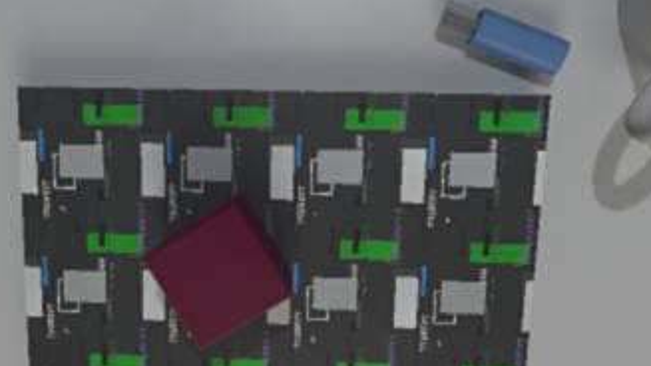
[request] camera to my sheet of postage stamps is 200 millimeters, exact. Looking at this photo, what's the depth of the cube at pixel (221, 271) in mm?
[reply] About 224 millimeters.
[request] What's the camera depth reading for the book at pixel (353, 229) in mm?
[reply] About 270 millimeters.
